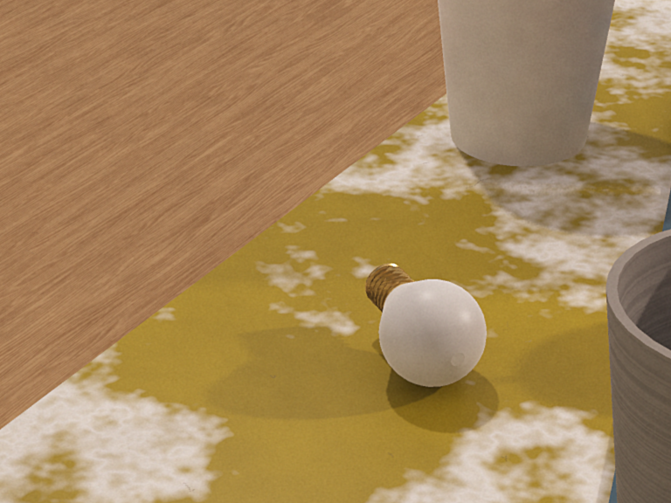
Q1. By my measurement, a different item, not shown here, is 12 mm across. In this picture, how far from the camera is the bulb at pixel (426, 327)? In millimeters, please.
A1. 638 mm

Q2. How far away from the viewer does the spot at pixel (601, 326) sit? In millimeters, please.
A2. 697 mm

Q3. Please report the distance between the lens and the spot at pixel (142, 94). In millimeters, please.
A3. 2898 mm

